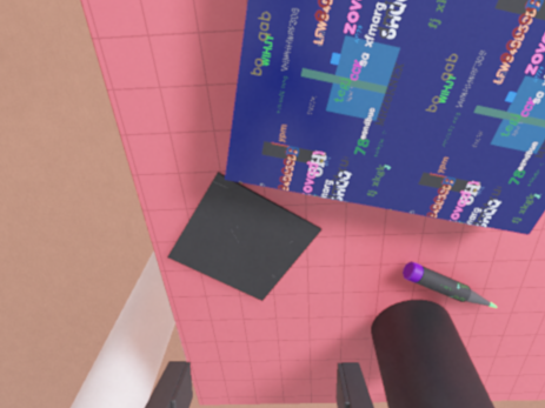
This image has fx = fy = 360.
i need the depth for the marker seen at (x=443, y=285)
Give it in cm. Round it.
29 cm
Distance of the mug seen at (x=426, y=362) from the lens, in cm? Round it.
27 cm
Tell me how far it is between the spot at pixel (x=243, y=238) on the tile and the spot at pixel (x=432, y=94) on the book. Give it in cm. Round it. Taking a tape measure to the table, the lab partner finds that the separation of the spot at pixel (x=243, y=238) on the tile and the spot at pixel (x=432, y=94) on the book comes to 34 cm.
34 cm
